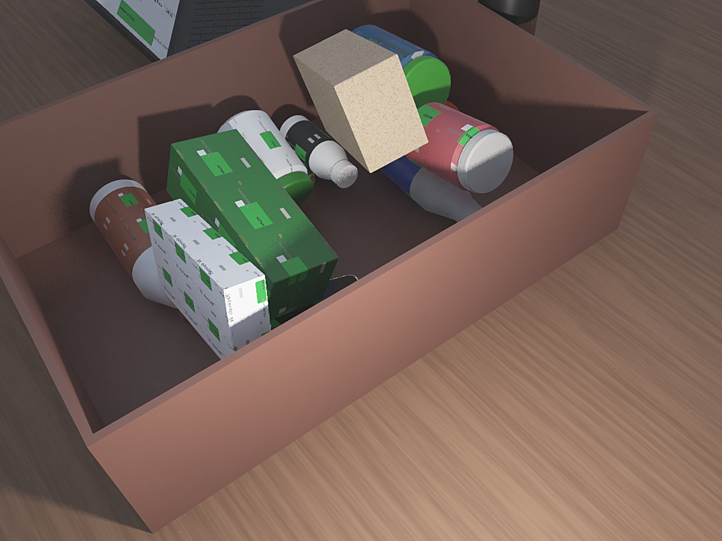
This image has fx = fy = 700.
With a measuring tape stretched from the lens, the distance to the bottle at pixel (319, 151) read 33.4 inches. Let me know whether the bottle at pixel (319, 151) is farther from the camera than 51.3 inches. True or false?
False
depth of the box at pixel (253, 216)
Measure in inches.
28.1 inches
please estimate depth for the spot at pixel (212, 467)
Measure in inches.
24.5 inches
